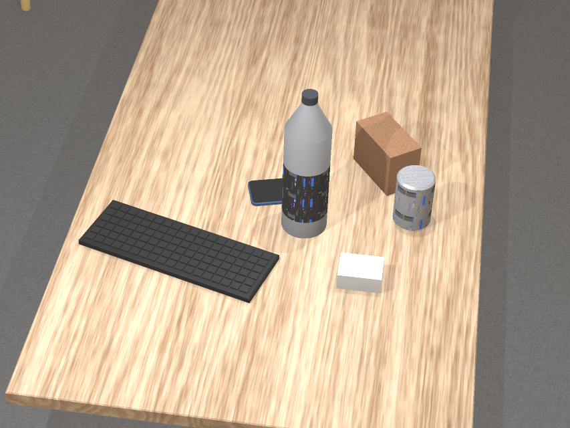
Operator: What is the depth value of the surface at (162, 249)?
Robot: Relative to the camera, the surface at (162, 249) sits at a depth of 253 cm.
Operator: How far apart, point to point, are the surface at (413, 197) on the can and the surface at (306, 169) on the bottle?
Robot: The surface at (413, 197) on the can and the surface at (306, 169) on the bottle are 22 cm apart.
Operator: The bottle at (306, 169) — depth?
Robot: The range from the camera to the bottle at (306, 169) is 248 cm.
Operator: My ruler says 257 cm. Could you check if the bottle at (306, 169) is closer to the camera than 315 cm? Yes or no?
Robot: Yes.
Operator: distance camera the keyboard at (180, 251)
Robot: The scene depth at the keyboard at (180, 251) is 263 cm.
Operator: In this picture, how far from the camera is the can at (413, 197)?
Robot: Measured from the camera, the can at (413, 197) is 265 cm away.
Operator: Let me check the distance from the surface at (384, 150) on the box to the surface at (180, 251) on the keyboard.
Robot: The segment joining the surface at (384, 150) on the box and the surface at (180, 251) on the keyboard has a length of 47 cm.
